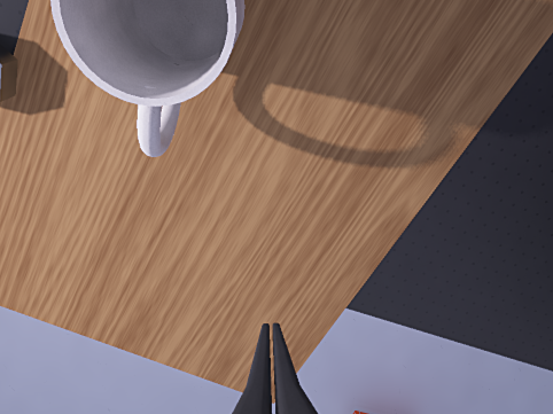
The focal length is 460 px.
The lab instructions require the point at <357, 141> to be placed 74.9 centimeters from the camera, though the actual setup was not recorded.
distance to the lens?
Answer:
Approx. 31.3 centimeters.
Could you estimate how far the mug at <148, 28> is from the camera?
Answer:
Approx. 27.6 centimeters.
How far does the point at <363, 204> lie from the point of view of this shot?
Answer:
Approx. 33.3 centimeters.
